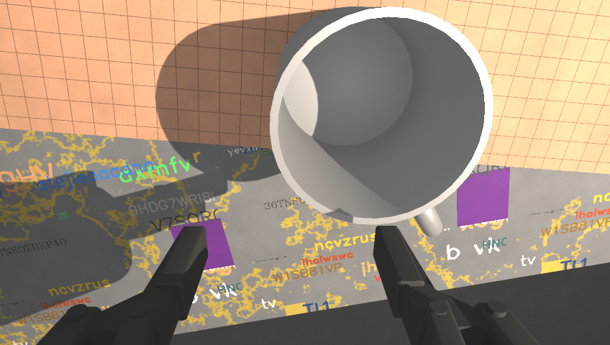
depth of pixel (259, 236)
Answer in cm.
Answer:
26.7
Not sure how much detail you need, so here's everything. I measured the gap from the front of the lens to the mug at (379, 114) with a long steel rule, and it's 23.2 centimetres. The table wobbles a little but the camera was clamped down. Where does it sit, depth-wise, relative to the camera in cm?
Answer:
23.2
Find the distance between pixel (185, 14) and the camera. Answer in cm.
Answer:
20.9
